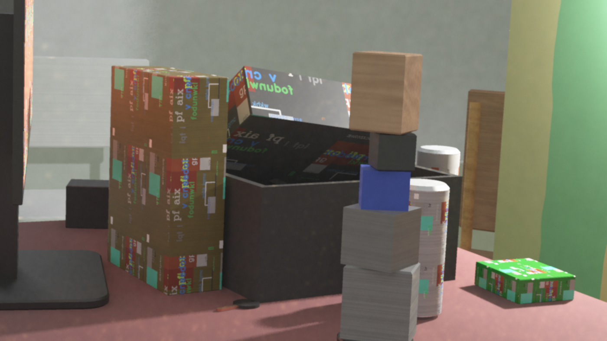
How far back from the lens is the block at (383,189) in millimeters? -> 785
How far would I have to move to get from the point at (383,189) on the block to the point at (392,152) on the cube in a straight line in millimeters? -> 28
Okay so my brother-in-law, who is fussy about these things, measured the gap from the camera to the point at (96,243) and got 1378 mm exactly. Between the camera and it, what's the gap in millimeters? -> 1378
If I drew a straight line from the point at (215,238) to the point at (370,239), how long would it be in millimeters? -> 411
